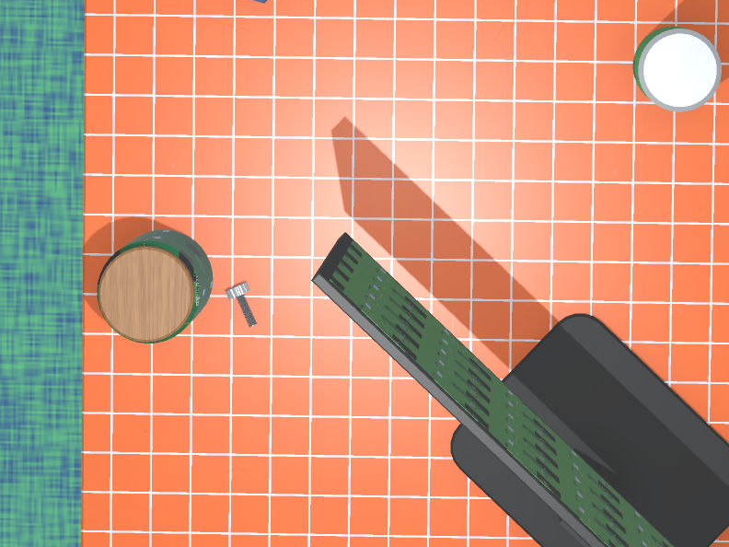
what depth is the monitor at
2.77m.

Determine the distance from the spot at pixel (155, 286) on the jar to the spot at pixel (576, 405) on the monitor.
0.38m.

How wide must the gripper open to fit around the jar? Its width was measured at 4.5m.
That 4.5m doesn't fit this picture. I'd estimate 0.08m.

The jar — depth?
2.63m.

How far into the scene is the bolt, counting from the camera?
2.76m.

